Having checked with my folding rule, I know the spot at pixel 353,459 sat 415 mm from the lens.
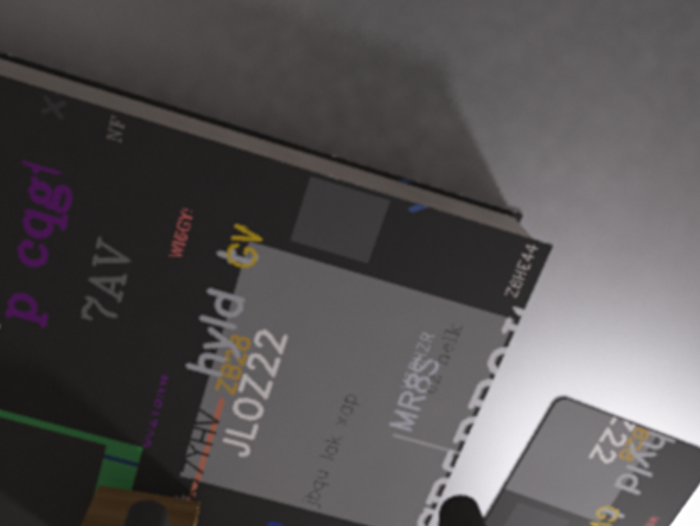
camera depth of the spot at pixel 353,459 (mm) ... 415
